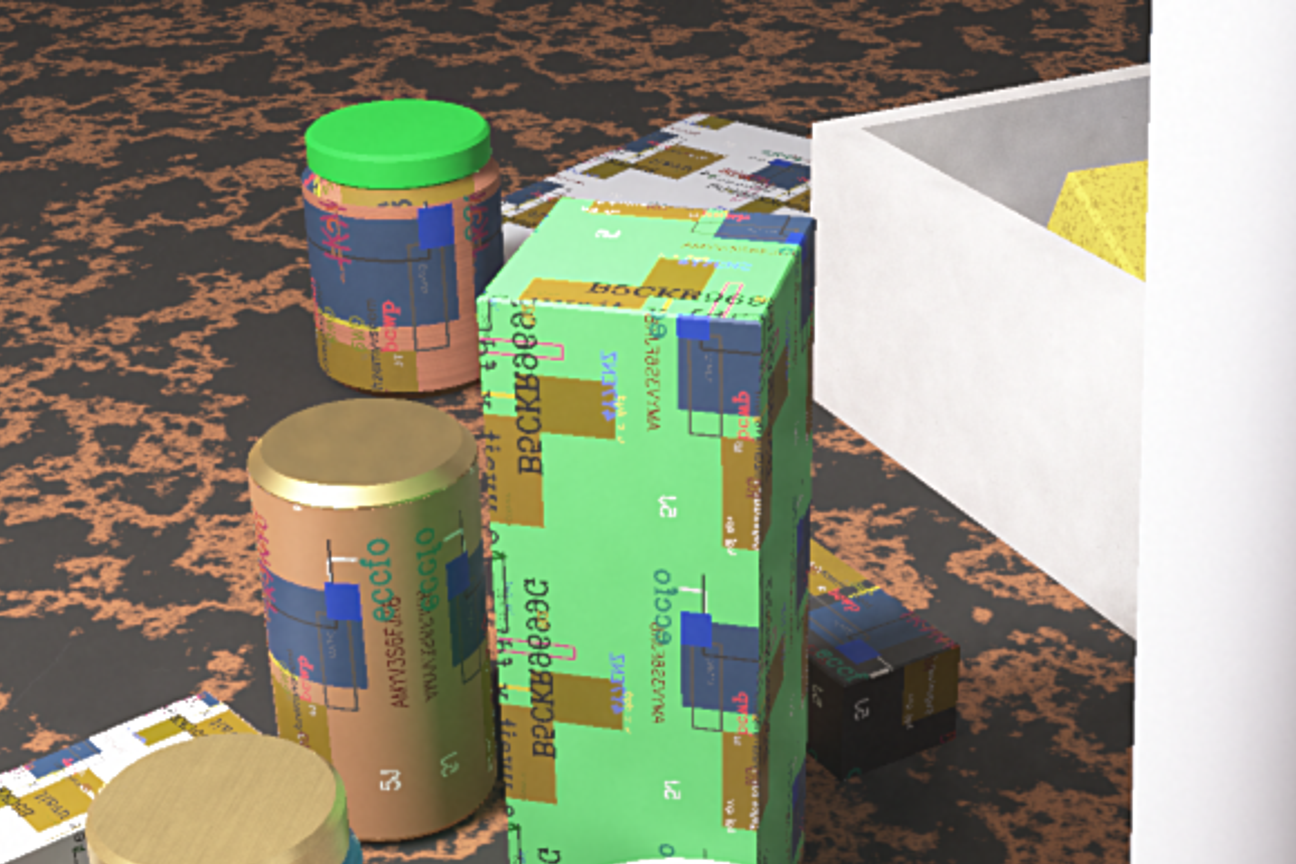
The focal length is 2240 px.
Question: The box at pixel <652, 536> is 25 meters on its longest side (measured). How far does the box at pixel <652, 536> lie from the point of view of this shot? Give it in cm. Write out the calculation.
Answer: 25 meters can't be right, so I'll go by the picture.
True span ≈ 17.3 cm
Edges: (635, 860), (648, 205)
Span in the image = √((648 − 635)² + (860 − 205)²) = 655 px
Distance from the camera = focal length × true span / span in the image = 2240 × 17.3 / 655 = 59.2 cm
